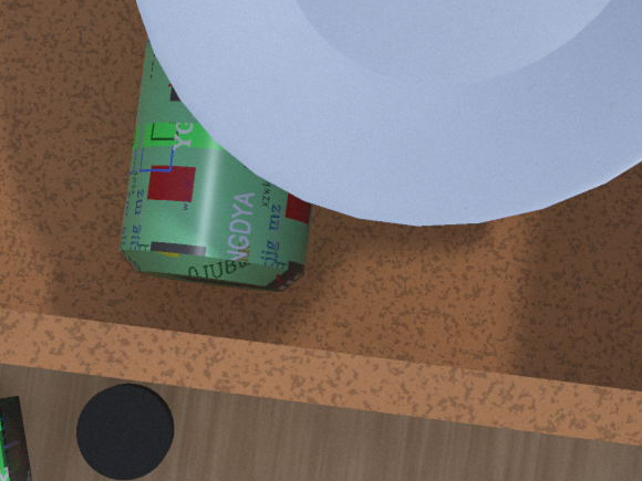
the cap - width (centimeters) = 3.4
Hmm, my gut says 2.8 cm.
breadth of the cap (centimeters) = 3.4
